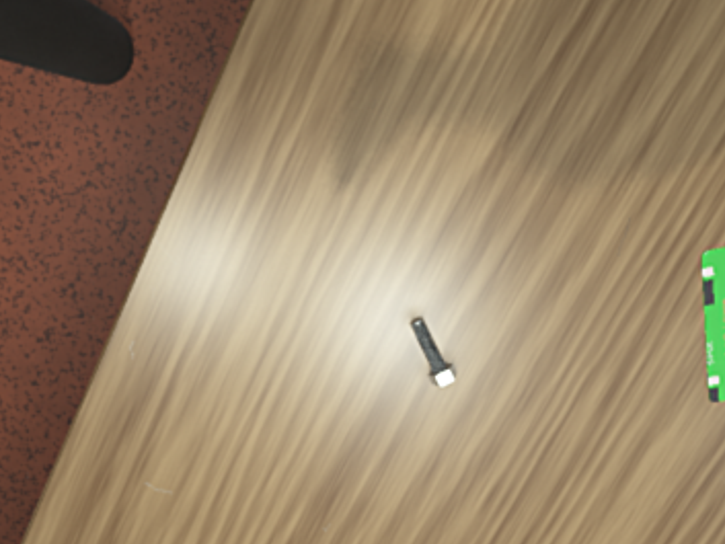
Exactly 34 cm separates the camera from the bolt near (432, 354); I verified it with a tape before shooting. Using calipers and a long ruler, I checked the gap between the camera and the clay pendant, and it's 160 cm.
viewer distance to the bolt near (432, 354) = 34 cm
